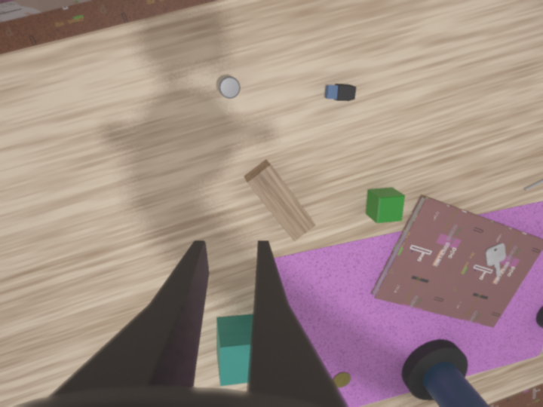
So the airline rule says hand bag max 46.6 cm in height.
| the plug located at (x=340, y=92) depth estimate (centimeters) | 36.4 |
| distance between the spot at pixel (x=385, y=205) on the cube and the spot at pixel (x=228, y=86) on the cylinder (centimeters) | 19.9 |
